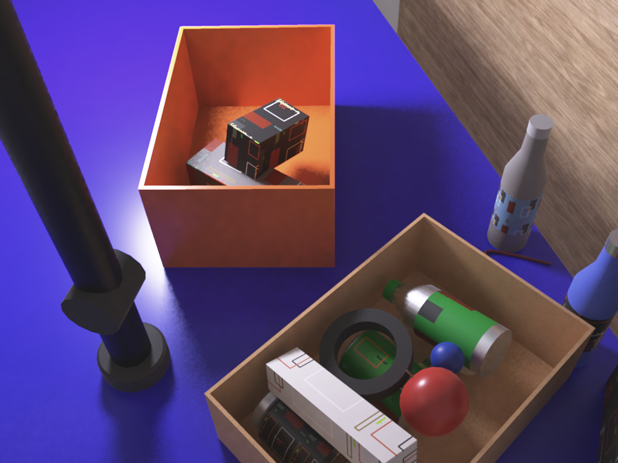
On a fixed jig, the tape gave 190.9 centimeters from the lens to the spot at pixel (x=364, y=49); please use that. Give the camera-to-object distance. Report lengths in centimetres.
190.9 centimeters
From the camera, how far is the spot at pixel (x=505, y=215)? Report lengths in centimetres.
approx. 135.4 centimeters
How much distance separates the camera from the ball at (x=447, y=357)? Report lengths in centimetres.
approx. 109.8 centimeters
